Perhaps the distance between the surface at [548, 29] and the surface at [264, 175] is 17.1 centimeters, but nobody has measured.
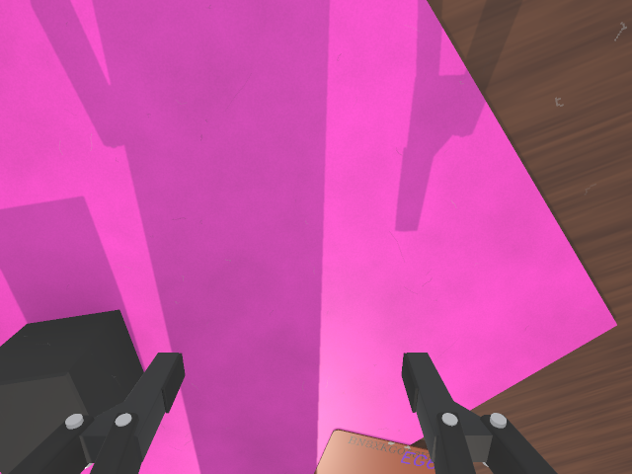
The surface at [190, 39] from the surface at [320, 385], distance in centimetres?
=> 17.3 centimeters
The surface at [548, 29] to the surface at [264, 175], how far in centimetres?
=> 12.7 centimeters
